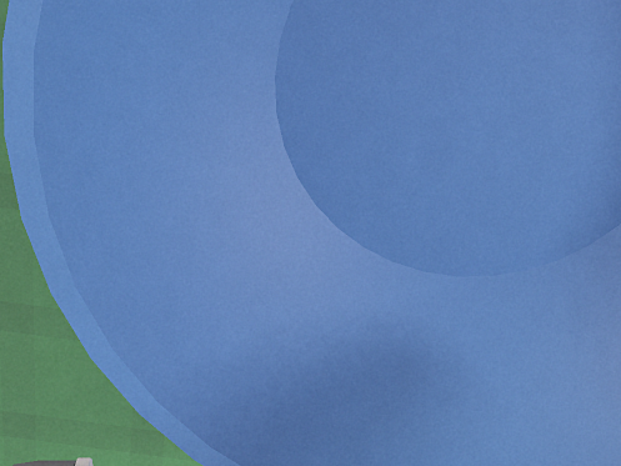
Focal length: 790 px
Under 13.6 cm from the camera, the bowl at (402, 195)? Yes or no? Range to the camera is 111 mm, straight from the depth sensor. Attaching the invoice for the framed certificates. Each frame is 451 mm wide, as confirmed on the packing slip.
Yes
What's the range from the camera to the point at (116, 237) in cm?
About 9.2 cm
